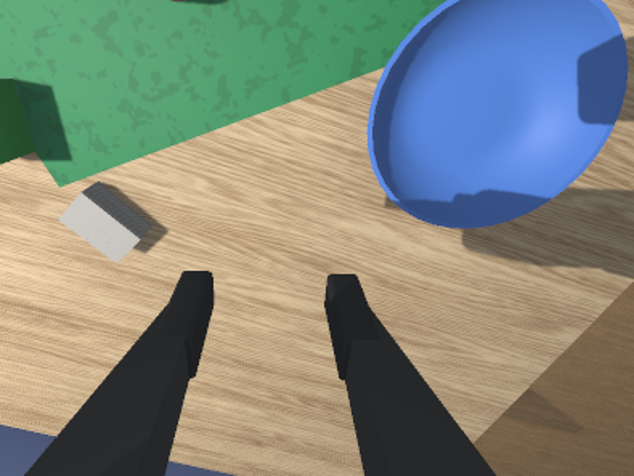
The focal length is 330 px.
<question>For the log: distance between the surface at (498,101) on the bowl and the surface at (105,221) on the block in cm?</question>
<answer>27.5</answer>
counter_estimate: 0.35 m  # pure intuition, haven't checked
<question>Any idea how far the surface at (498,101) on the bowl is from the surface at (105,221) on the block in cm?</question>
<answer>27.5</answer>
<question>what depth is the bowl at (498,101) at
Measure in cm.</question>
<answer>21.9</answer>
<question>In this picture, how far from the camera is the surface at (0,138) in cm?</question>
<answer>18.3</answer>
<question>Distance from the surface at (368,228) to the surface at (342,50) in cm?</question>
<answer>12.7</answer>
